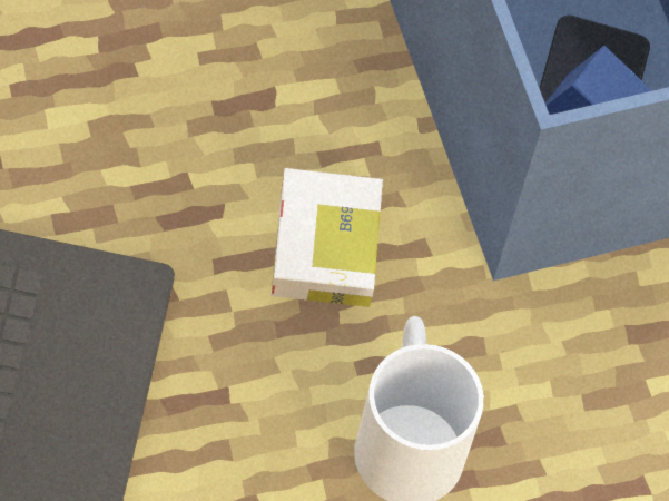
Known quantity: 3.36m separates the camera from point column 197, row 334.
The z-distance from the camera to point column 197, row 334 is 3.36m.
